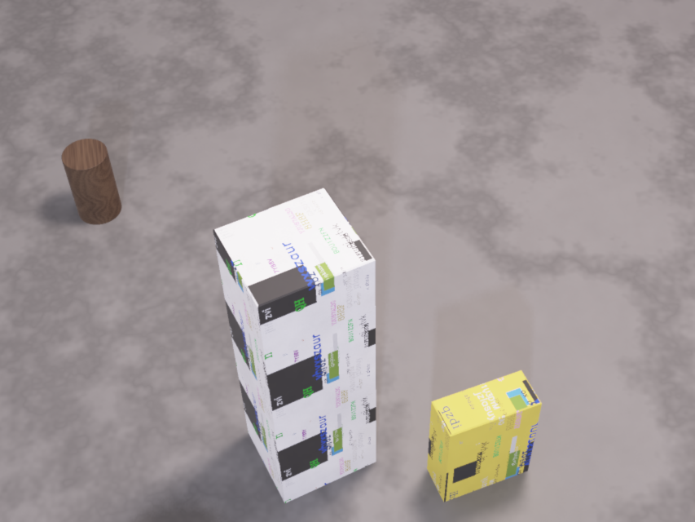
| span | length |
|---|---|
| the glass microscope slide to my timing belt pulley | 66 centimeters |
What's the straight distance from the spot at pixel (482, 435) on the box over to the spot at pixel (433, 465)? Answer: 6.1 centimeters
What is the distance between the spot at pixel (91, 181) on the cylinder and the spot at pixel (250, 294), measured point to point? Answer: 35.7 centimeters
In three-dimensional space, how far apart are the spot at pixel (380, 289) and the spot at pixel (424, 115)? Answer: 21.9 centimeters
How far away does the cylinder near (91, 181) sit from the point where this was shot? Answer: 89.4 centimeters
